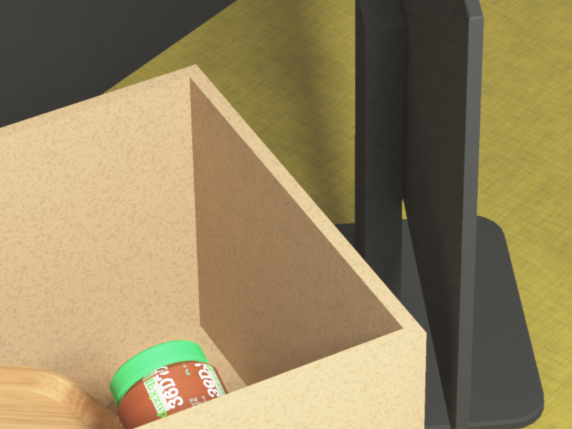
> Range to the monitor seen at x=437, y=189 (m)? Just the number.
1.76
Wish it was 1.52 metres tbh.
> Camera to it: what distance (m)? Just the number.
1.76
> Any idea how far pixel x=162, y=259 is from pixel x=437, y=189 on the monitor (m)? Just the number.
0.3
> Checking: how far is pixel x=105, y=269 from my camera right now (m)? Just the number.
1.98
